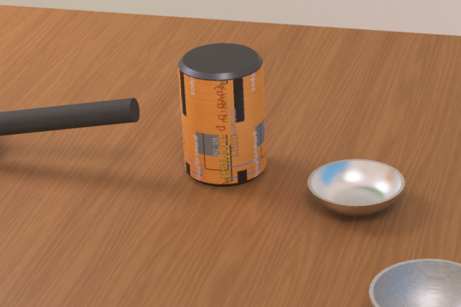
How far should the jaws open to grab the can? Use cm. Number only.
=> 7.2
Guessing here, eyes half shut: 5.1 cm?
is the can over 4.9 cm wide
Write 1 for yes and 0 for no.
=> 1
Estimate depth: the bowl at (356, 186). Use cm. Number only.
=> 116.4
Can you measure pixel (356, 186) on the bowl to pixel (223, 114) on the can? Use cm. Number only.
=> 13.3
